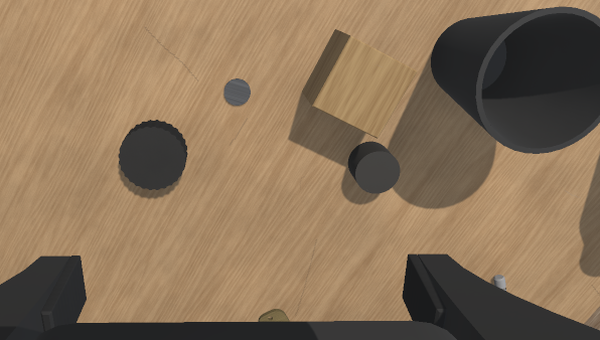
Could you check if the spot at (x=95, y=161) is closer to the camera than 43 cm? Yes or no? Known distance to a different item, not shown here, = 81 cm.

yes

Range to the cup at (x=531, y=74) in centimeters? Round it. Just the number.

35

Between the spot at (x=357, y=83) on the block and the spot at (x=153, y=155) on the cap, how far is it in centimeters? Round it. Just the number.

14

